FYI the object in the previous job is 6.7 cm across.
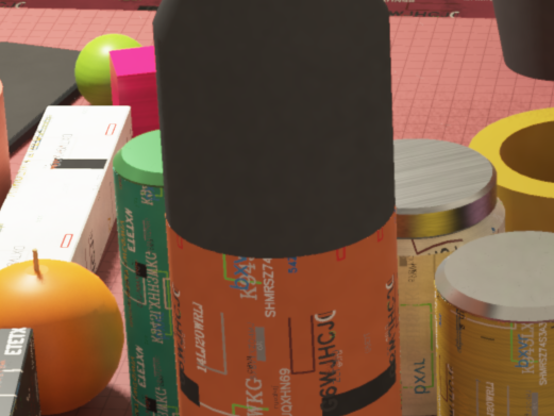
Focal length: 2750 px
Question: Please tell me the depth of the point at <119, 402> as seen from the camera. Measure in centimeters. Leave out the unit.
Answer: 123.2

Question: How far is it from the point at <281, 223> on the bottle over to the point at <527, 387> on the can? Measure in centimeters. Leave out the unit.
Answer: 13.5

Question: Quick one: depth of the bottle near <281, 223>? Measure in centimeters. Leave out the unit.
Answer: 100.5

